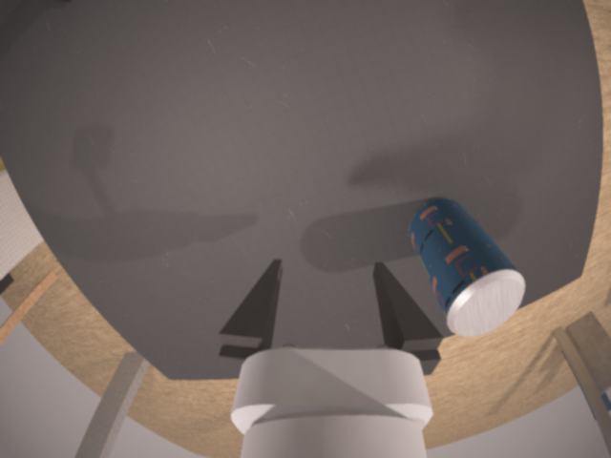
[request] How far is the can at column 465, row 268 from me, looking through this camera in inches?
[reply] Estimated at 6.3 in.
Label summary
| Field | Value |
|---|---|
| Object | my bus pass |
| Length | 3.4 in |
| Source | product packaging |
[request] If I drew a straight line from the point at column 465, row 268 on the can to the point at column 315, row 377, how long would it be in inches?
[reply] ~5.3 in
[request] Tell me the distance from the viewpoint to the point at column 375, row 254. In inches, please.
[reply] The point at column 375, row 254 sits about 11.1 in away.
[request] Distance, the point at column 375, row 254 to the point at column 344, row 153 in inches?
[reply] Around 4.5 in, point to point.
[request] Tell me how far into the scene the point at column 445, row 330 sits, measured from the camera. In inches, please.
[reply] 13.5 in, roughly.
